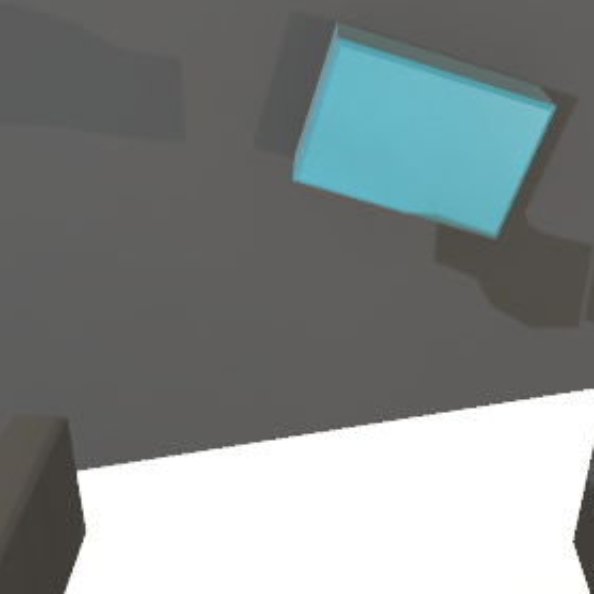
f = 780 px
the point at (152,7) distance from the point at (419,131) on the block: 81 millimetres
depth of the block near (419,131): 203 millimetres
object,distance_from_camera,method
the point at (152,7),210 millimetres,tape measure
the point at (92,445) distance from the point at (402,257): 133 millimetres
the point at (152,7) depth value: 210 millimetres
